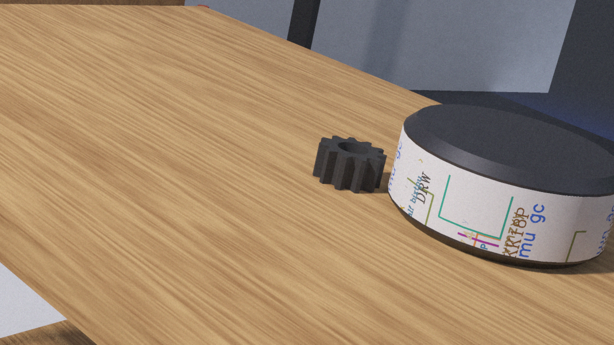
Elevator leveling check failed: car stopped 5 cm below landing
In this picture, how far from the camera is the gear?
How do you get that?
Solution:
True size ~ 2.7 cm
Edges: (316, 157), (382, 172)
Size in the image = sqrt((382 - 316)**2 + (172 - 157)**2) = 68 px
Focal length ~ 910 px
Distance = focal length * true size / size in the image = 910 * 2.7 / 68 = 36.1 cm
